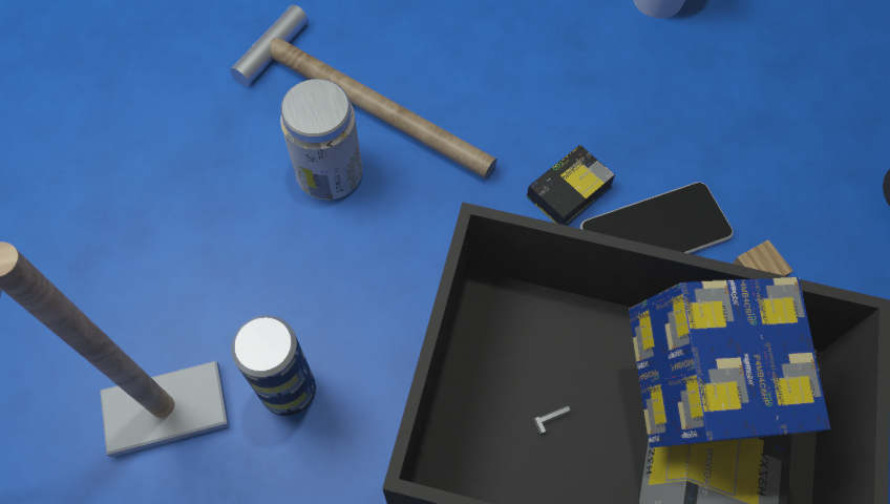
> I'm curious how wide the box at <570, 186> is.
Roughly 5.4 centimeters.
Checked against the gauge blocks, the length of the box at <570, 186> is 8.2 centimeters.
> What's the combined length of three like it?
That would be 24.6 centimeters.
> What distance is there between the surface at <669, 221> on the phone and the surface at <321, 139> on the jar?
I get 37.1 centimeters.
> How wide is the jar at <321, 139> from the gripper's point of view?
6.8 centimeters
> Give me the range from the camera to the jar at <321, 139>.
77.7 centimeters.
